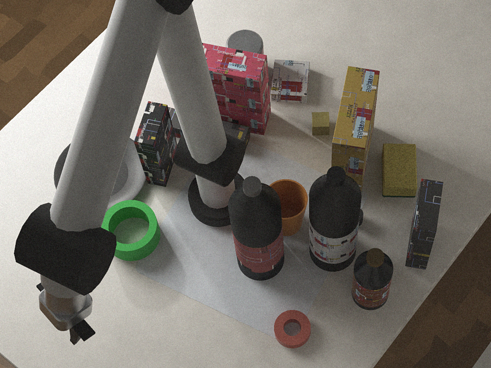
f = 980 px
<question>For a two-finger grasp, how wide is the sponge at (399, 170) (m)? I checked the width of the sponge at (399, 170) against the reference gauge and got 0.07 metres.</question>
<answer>Using the given value, 0.07 metres.</answer>
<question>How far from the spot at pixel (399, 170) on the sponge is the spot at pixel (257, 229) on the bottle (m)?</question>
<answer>It comes to 0.41 metres.</answer>
